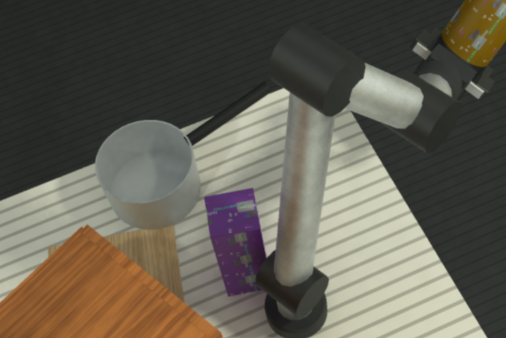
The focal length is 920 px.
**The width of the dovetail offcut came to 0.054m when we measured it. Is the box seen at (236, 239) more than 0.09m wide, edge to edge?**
no

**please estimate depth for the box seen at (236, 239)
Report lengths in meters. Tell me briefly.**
Maybe 1.39m.

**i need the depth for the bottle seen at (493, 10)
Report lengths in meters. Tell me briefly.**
1.36m or so.

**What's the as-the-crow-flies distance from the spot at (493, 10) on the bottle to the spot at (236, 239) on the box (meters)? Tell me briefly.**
About 0.51m, straight-line.

